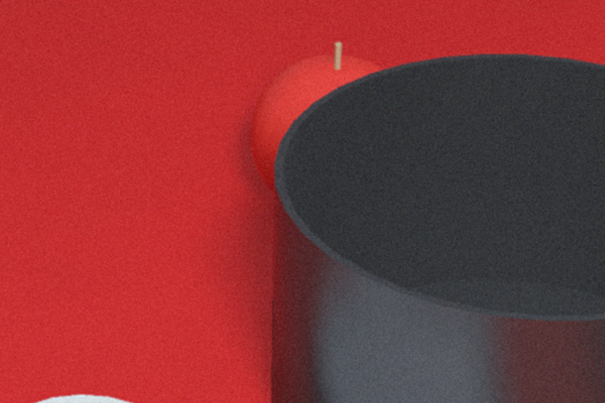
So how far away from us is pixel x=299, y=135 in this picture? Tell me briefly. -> 109.9 cm, roughly.
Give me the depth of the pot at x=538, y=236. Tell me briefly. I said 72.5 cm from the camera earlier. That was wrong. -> The camera is 117.8 cm from the pot at x=538, y=236.
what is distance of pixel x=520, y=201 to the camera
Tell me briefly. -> That's 117.2 cm.
